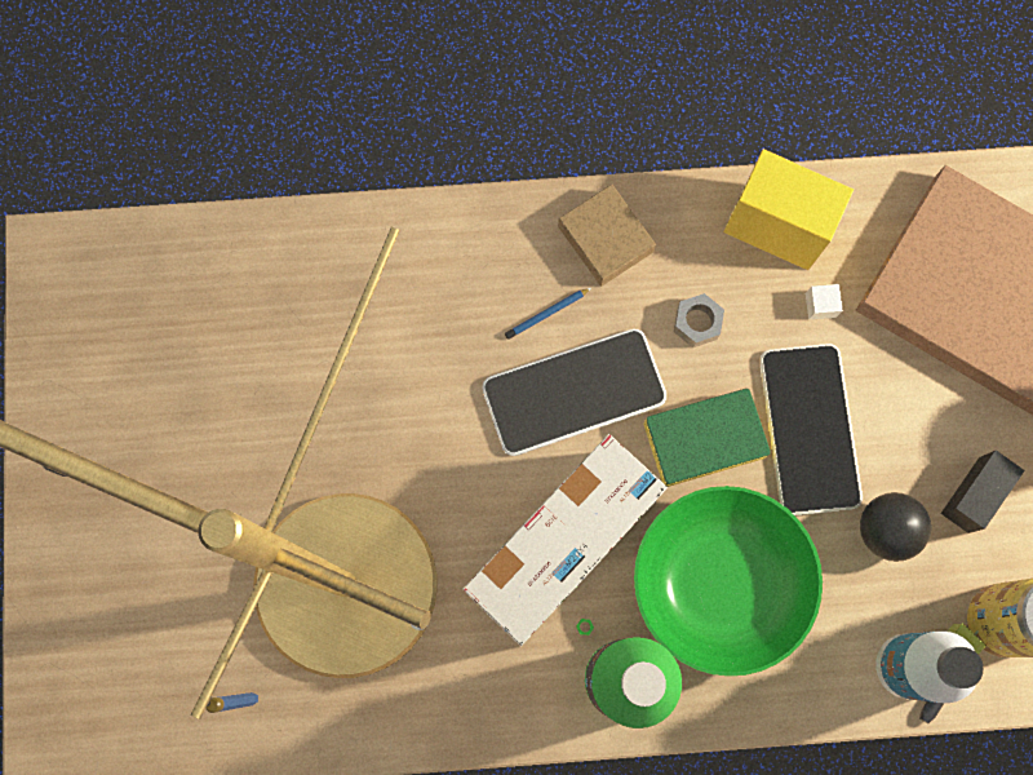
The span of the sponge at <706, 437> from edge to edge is 6 centimetres.
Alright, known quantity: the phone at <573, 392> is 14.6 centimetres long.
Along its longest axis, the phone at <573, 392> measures 14.6 centimetres.
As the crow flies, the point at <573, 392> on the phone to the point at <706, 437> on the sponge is 11.9 centimetres.
